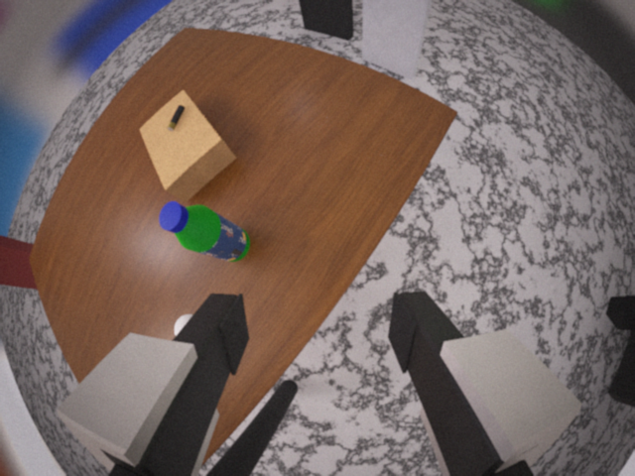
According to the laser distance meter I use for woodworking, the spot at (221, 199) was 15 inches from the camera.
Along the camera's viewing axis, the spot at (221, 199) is 15 inches out.
